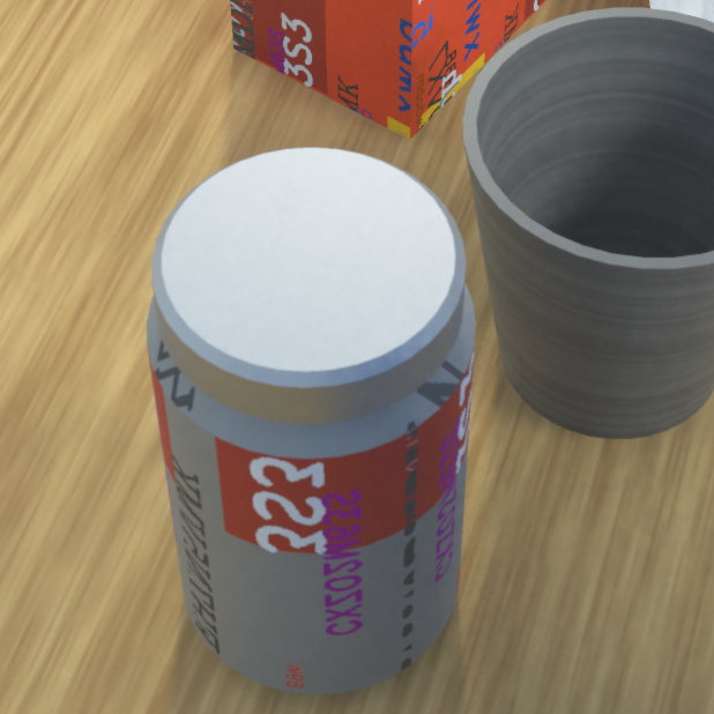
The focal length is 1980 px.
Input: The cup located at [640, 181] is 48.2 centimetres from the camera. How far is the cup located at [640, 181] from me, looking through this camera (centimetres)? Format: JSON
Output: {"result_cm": 48.2}
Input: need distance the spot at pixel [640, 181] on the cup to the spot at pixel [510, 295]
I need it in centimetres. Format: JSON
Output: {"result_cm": 6.1}
